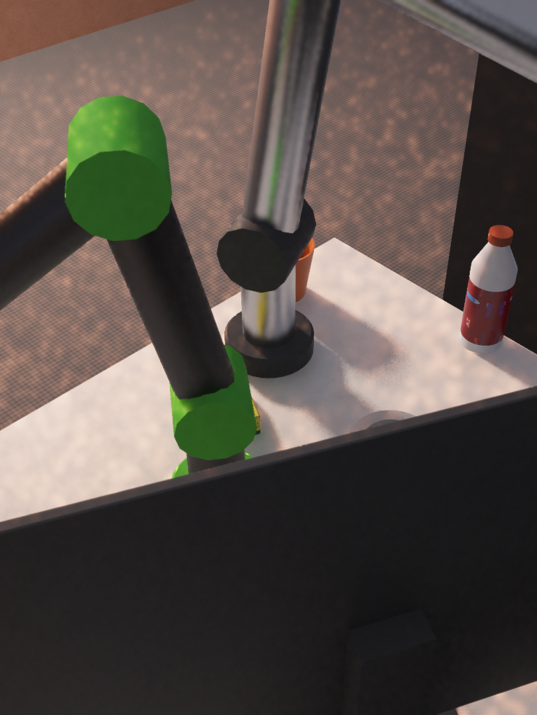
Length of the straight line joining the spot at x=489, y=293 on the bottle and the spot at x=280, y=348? ~282 mm
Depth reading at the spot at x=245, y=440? It's about 933 mm away.
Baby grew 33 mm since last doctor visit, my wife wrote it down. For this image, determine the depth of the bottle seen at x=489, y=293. That's 1174 mm.
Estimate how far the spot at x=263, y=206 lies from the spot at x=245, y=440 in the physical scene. Roughly 289 mm.
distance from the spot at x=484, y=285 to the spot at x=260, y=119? Looks like 380 mm.
